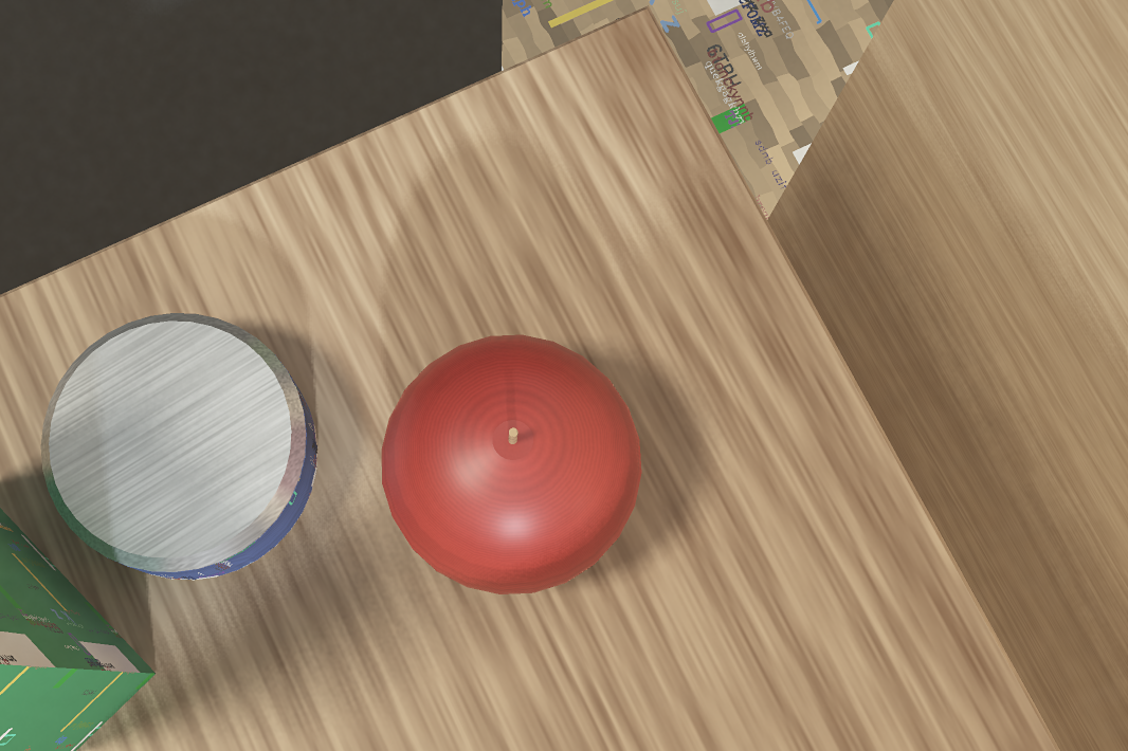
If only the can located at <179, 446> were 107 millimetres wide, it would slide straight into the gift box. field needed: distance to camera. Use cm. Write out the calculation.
True span ≈ 8.4 cm
Edge pixels: (71, 529), (285, 369)
Span in pixels = √((285 - 71)² + (529 - 369)²) = 267 px
Focal length ≈ 1210 px
Distance from the camera = focal length · true span / span in pixels = 1210 · 8.4 / 267 = 38.1 cm
